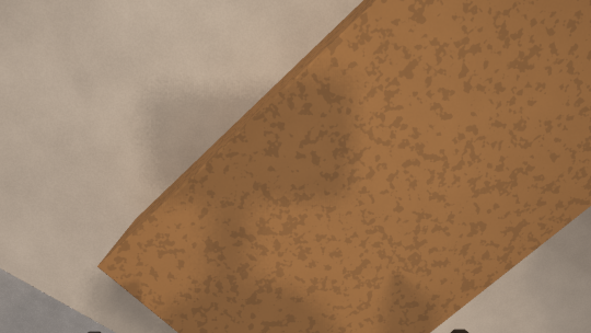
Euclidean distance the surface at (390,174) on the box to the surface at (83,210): 14.4 cm
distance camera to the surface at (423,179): 14.2 cm
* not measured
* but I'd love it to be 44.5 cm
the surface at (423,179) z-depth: 14.2 cm
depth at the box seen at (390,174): 14 cm
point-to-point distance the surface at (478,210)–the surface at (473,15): 7 cm
